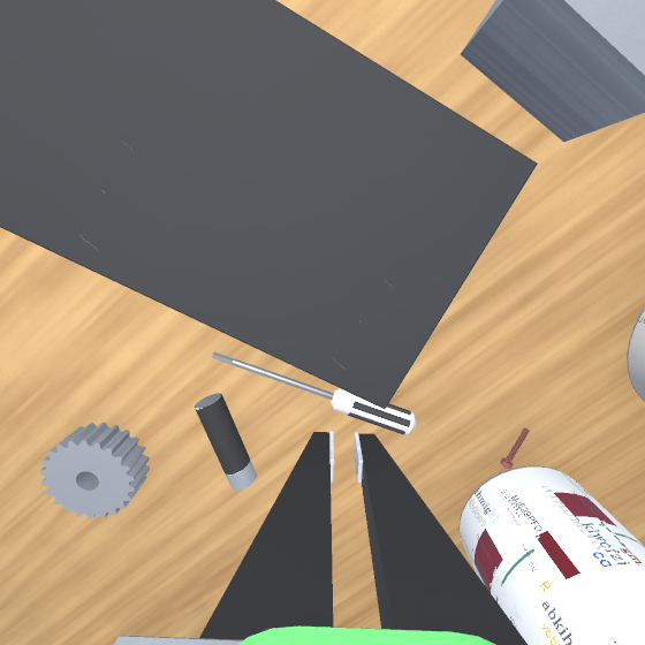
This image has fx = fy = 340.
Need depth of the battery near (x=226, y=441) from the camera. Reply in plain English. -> 17 centimetres or so.
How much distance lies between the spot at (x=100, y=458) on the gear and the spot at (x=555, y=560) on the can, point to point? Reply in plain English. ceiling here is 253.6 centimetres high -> roughly 20.9 centimetres
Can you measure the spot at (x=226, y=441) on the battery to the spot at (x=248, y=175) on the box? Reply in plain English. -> My estimate is 12.3 centimetres.
